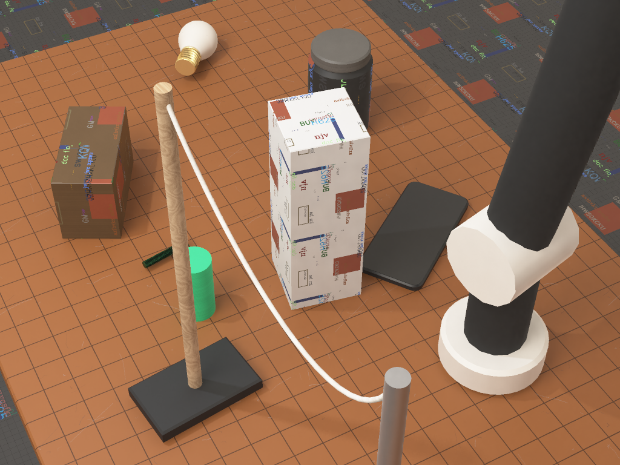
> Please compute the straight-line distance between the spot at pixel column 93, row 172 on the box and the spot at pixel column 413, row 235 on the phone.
Approximately 13 inches.
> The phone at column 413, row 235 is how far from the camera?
Roughly 44.8 inches from the viewpoint.
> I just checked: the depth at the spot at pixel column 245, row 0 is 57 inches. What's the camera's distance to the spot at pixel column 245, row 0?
57 inches.
